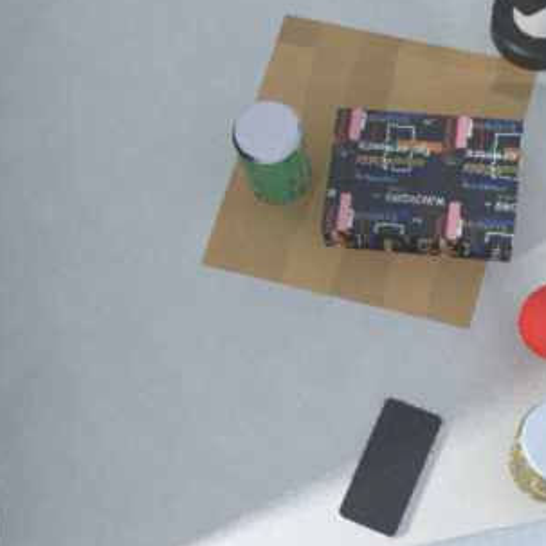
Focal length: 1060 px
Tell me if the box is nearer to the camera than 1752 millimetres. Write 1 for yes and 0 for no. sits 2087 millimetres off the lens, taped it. 0
